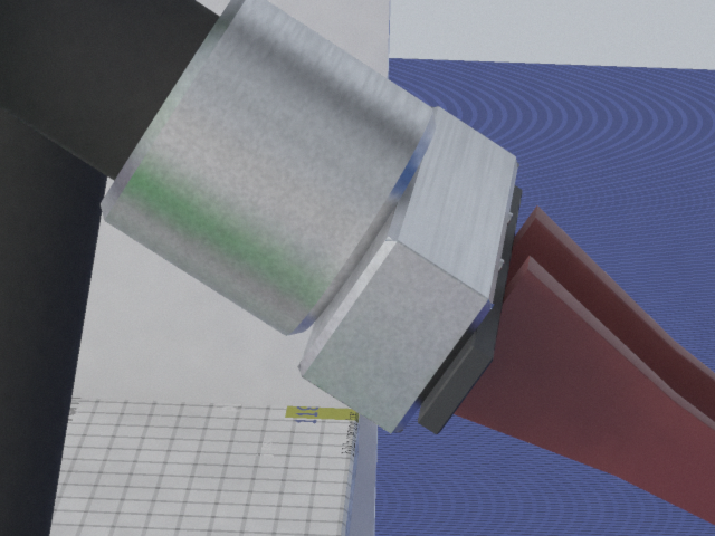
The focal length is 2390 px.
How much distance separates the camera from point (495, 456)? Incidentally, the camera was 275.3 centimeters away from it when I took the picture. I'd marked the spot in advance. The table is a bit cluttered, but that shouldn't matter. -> 275.3 centimeters.
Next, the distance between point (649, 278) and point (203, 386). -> Around 220 centimeters.
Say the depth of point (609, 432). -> Around 52.6 centimeters.
